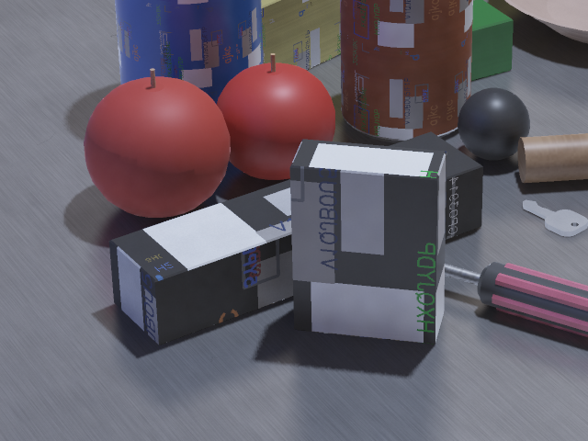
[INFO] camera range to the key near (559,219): 108.7 centimeters.
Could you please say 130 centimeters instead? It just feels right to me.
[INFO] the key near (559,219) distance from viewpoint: 108.7 centimeters.
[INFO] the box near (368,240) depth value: 97.3 centimeters.
